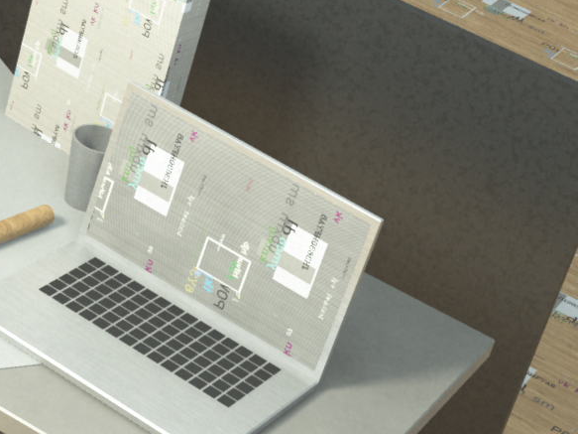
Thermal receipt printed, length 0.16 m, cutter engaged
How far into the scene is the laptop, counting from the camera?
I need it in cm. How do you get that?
Physical size: about 34.2 cm
Edges: (86, 211), (327, 365)
Size in pixels = sqrt((327 - 86)^2 + (365 - 211)^2) = 286 px
Focal length: about 2170 px
Depth = focal length * physical size / size in pixels = 2170 * 34.2 / 286 = 259.5 cm
